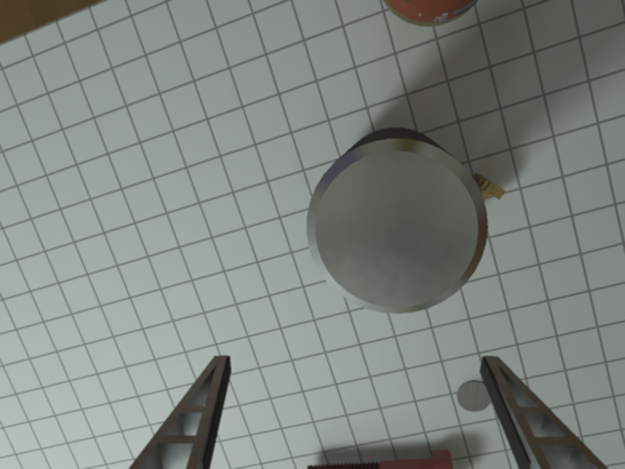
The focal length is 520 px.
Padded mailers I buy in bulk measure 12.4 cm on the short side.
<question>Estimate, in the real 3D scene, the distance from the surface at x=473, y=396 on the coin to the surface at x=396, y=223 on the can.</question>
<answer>18.8 cm</answer>
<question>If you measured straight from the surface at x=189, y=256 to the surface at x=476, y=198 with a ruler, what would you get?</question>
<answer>20.6 cm</answer>
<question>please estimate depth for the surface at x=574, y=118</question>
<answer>28.3 cm</answer>
